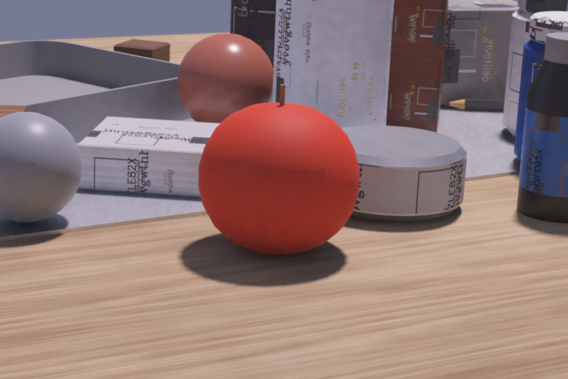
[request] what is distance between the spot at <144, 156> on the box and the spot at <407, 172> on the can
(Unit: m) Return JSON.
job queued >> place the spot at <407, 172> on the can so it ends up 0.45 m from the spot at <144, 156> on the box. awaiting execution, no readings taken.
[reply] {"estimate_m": 0.148}
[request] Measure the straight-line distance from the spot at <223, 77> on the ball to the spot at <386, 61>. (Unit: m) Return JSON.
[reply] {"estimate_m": 0.108}
